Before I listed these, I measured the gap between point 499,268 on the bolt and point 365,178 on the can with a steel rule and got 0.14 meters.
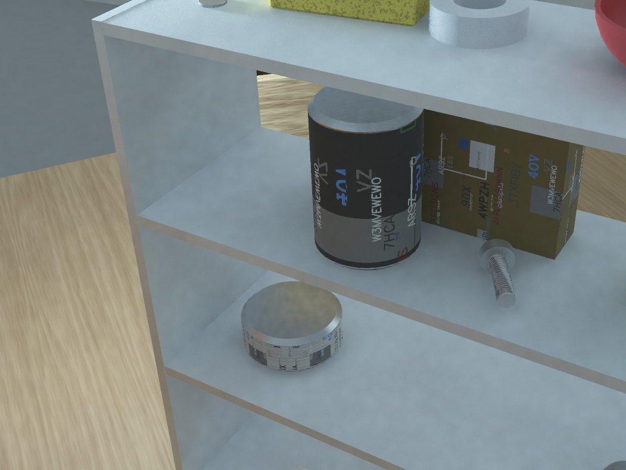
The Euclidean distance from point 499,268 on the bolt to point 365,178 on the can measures 0.14 meters.
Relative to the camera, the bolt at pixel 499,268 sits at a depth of 0.786 meters.
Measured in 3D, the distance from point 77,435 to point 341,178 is 0.666 meters.
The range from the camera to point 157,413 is 1.276 meters.
